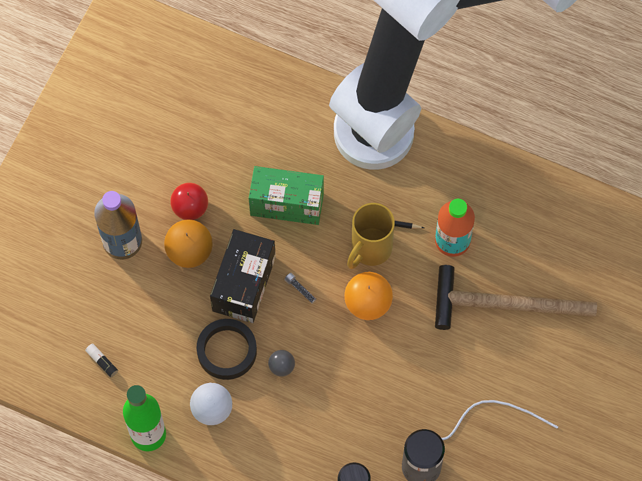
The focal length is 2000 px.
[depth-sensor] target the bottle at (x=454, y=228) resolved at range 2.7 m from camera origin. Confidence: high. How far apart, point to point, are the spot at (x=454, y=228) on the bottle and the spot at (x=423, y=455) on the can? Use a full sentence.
A string stretched from the spot at (x=454, y=228) on the bottle to the spot at (x=423, y=455) on the can would measure 0.32 m.
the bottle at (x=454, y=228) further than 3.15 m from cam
No
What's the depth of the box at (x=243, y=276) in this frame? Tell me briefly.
The box at (x=243, y=276) is at a depth of 2.71 m.
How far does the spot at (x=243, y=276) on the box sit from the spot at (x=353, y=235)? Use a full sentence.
The segment joining the spot at (x=243, y=276) on the box and the spot at (x=353, y=235) has a length of 0.16 m.
